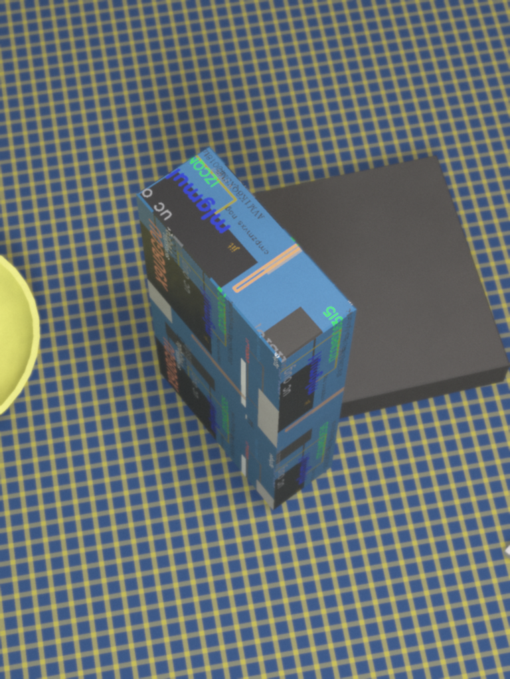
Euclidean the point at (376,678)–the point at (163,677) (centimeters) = 10
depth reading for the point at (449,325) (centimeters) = 70
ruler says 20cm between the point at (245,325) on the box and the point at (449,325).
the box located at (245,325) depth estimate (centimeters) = 56
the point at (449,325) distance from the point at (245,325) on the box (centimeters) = 20
